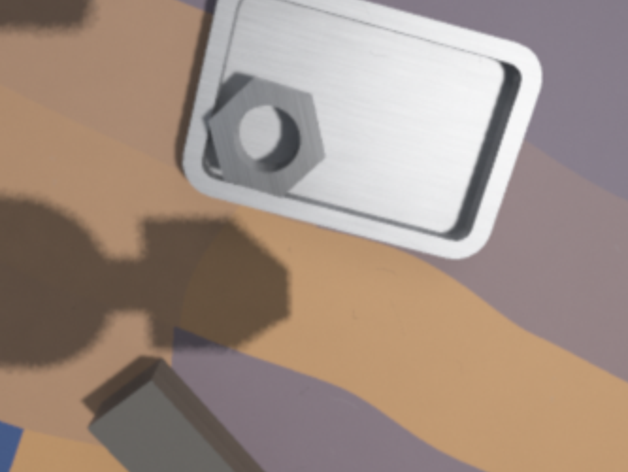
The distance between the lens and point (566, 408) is 259 mm.
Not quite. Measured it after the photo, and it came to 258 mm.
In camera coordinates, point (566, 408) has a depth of 258 mm.
